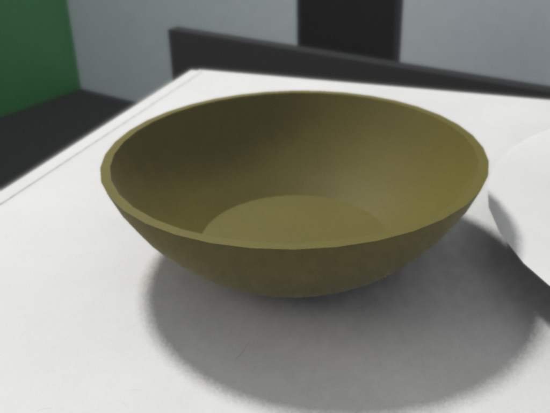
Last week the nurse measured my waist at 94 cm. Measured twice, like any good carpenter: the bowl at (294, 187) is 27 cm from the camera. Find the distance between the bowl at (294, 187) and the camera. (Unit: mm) 270 mm
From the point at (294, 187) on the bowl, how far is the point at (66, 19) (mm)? 4044 mm
